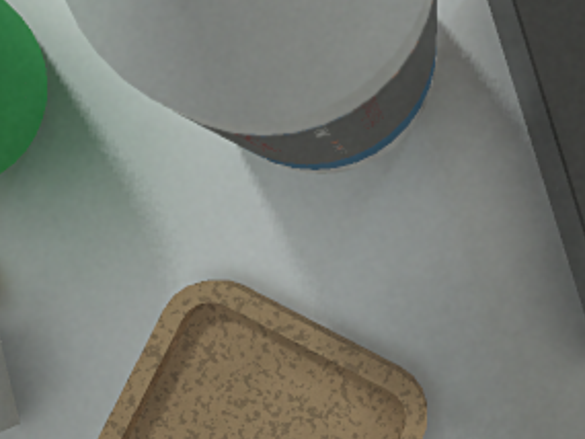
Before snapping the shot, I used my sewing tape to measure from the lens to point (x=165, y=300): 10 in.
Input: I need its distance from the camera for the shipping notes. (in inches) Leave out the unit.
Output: 10
